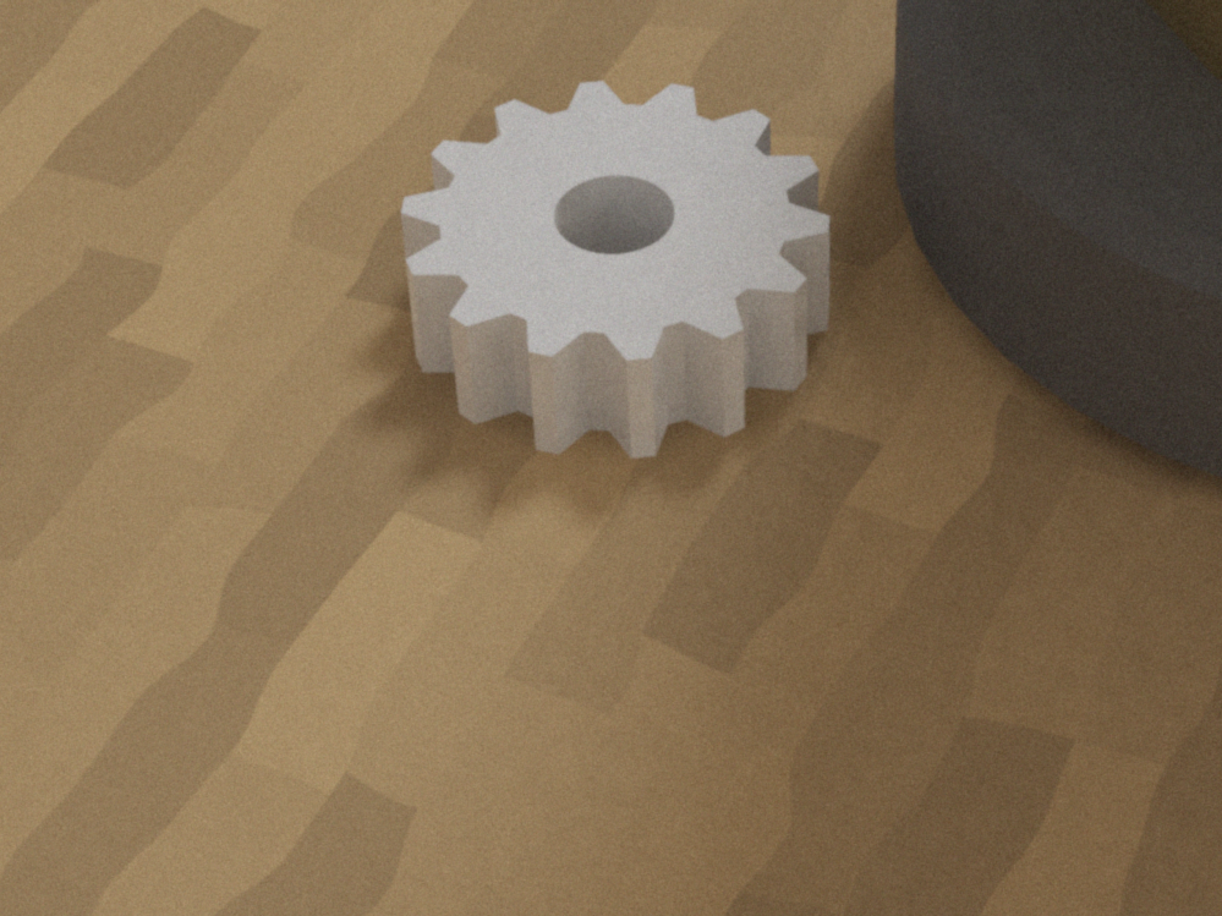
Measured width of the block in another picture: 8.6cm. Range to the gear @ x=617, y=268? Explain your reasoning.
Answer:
Real size ≈ 5.2 cm
Opposite edges: (407, 269), (828, 269)
Size in pixels = 828 - 407 = 421 px
Focal length ≈ 3400 px
Distance from the camera = focal length × real size / size in pixels = 3400 × 5.2 / 421 = 42.0 cm
